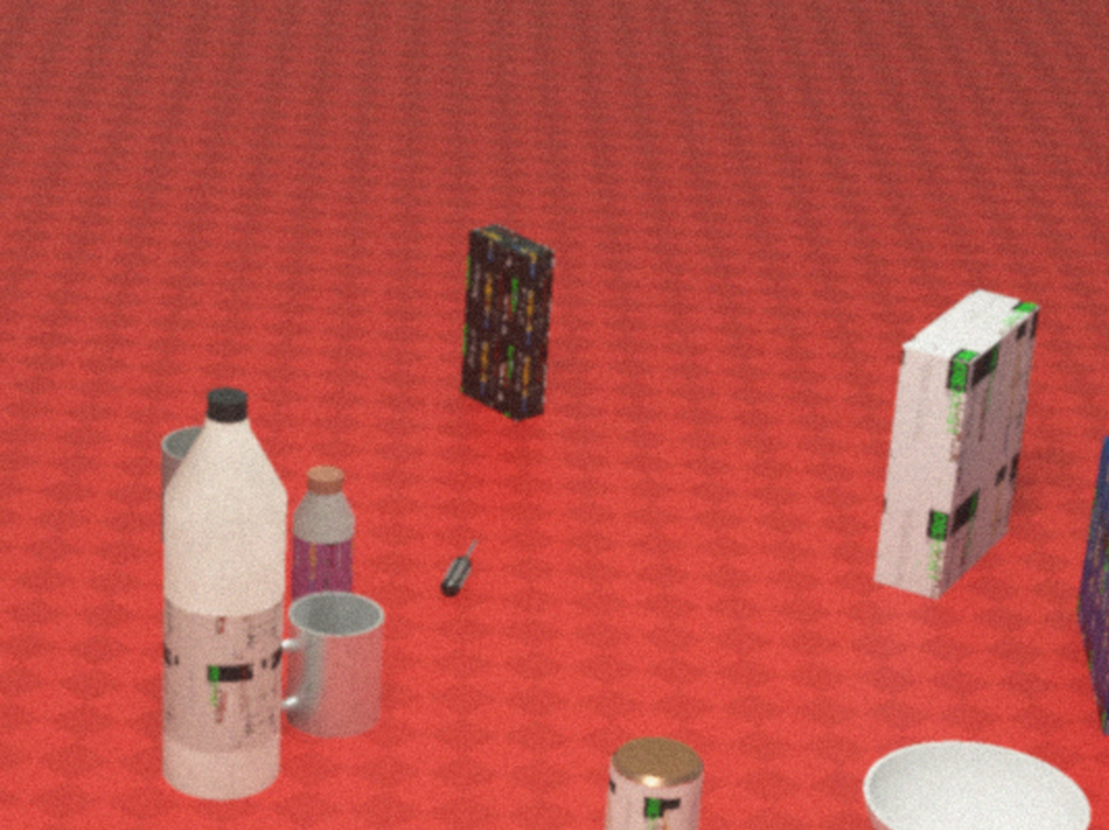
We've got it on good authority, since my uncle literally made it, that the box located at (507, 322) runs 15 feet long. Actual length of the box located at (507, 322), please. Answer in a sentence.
15 feet can't be right. It looks like about 0.6 feet.
